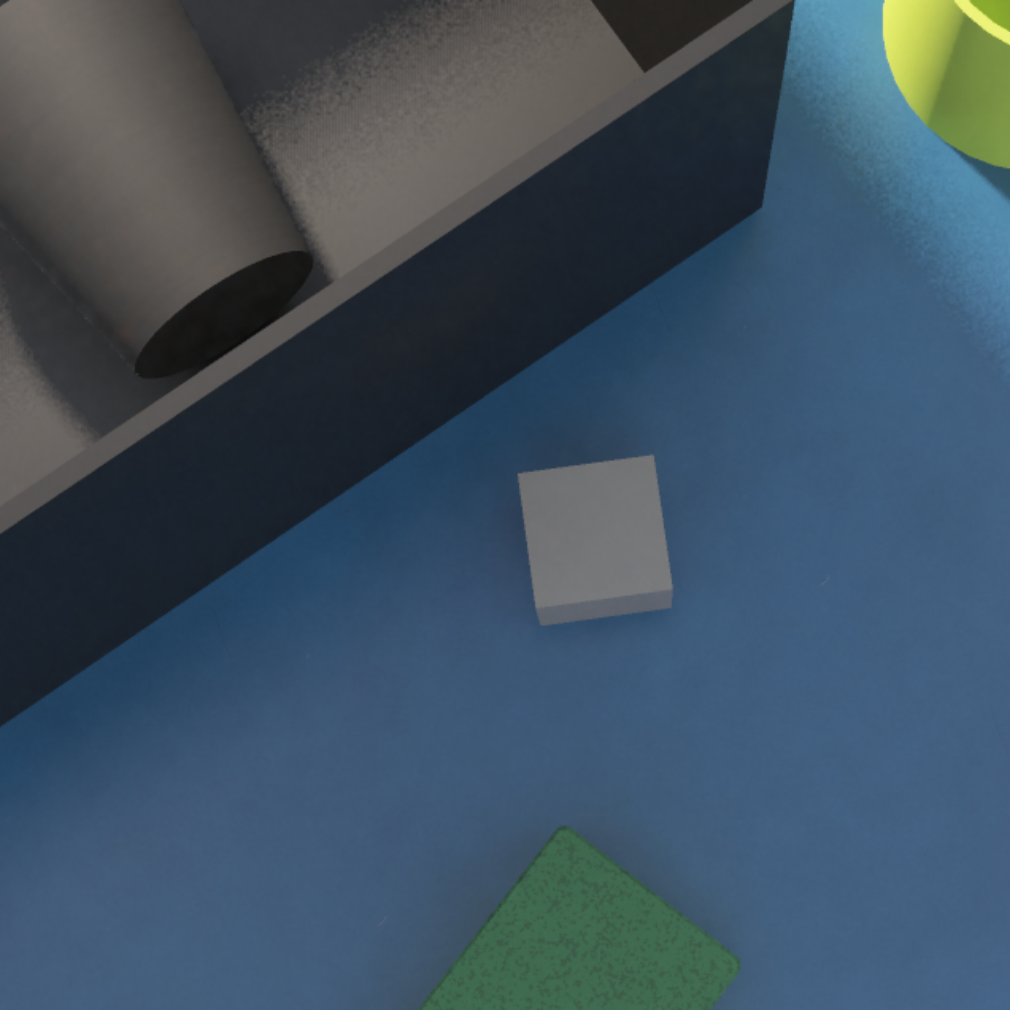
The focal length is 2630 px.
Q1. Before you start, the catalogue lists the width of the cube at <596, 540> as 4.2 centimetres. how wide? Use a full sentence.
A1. The true width of the cube at <596, 540> is 4.2 centimetres.

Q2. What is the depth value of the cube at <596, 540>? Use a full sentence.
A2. Relative to the camera, the cube at <596, 540> sits at a depth of 80.8 centimetres.

